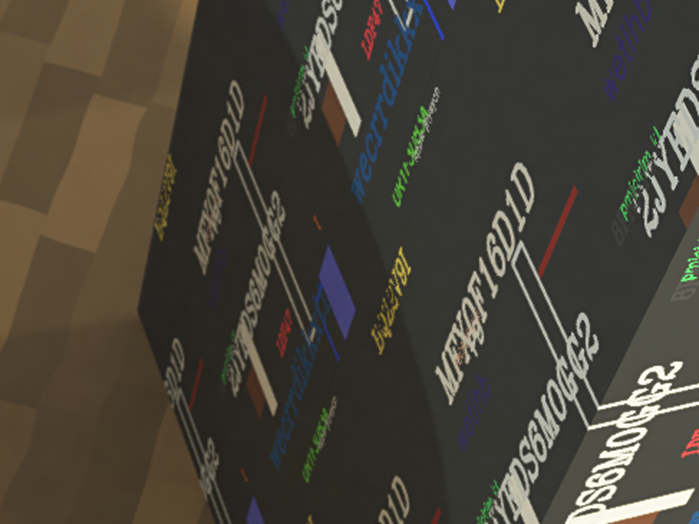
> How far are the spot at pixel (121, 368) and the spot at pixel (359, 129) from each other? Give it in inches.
4
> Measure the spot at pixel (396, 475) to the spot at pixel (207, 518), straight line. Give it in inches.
3
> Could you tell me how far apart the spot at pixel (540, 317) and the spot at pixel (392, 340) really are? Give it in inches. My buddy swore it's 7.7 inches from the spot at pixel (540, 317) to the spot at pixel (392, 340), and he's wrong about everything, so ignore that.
1.5
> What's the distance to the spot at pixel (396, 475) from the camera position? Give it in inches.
10.5
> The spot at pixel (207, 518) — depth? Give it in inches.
13.3
